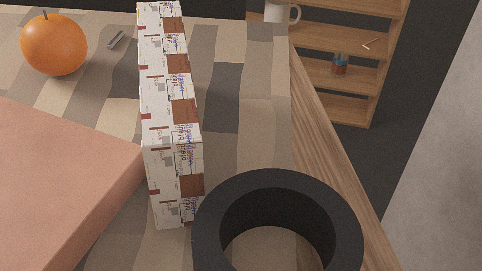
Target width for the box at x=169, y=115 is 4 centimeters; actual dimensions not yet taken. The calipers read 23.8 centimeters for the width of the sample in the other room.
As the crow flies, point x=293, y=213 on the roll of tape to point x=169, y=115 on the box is 11.6 centimeters.
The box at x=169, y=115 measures 3.8 centimeters across.
